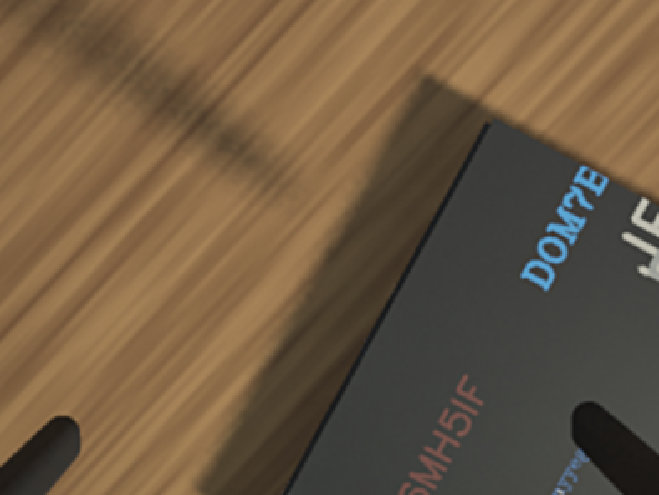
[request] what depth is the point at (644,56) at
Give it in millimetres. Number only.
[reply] 189
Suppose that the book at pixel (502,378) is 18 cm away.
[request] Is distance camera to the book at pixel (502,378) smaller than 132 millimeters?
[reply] no
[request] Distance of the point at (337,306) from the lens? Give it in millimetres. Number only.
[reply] 190
